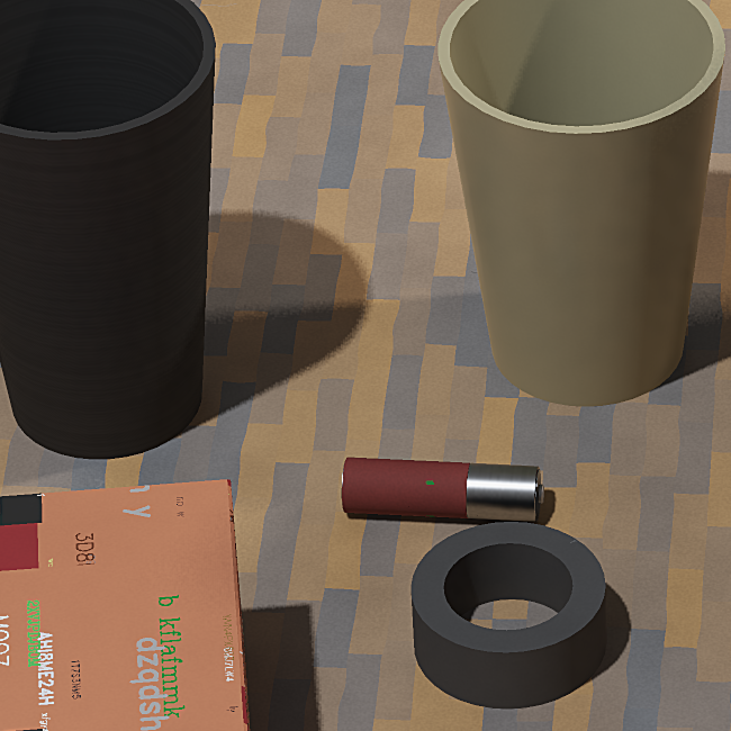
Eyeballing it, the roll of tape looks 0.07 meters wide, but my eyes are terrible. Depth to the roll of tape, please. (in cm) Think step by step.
Actual size ~ 4.7 cm
Endpoints: (413, 615), (605, 615)
Size in pixels = 605 - 413 = 192 px
Focal length ~ 5100 px
Depth = focal length * actual size / size in pixels = 5100 * 4.7 / 192 = 124.8 cm
